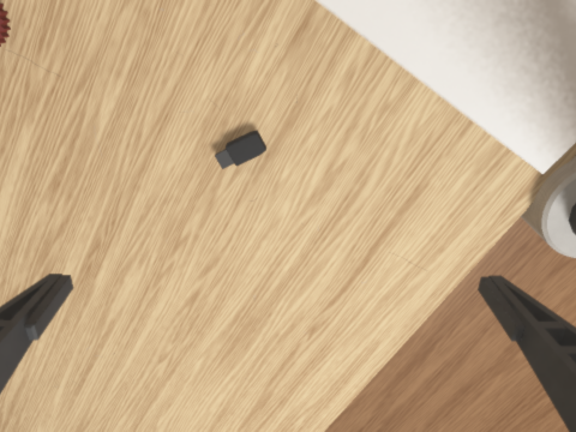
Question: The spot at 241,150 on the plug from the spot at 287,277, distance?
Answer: 13.5 cm.

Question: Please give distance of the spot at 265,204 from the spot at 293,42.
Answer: 13.5 cm.

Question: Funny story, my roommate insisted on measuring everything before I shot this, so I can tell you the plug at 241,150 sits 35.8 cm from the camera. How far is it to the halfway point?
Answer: 17.9 cm.

